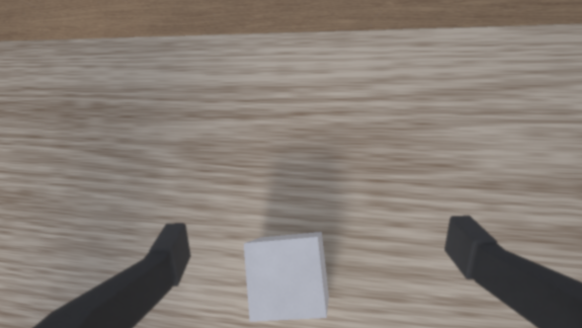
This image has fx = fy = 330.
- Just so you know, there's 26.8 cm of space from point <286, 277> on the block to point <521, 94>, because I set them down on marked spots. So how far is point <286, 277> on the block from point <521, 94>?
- 26.8 cm.
